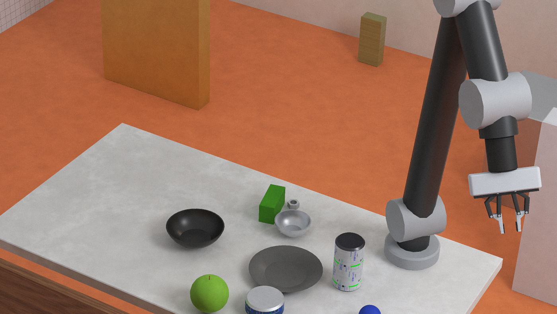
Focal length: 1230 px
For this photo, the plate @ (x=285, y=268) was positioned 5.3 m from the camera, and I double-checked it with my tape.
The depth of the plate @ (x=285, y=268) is 5.3 m.
